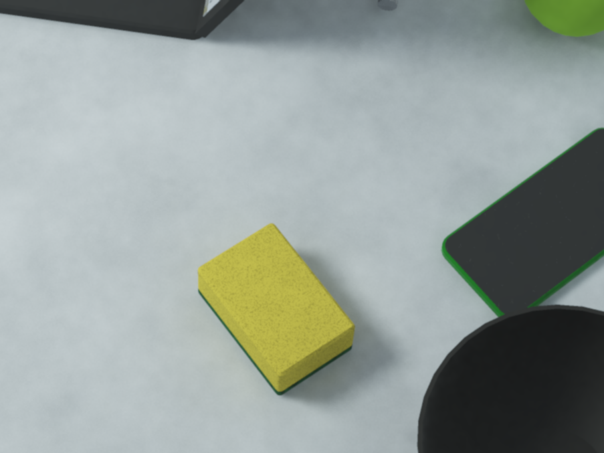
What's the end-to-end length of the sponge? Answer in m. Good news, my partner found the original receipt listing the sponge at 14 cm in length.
0.14 m

